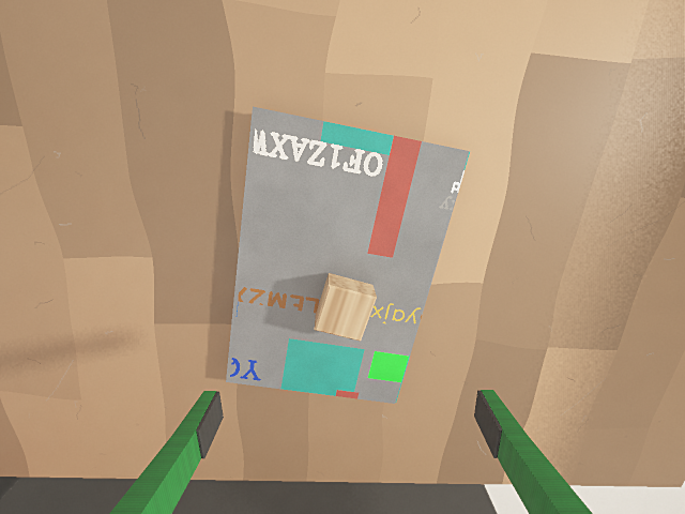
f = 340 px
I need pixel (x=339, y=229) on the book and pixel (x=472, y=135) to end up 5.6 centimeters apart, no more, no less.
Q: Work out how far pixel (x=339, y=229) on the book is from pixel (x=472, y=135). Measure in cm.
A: 9.1 centimeters.
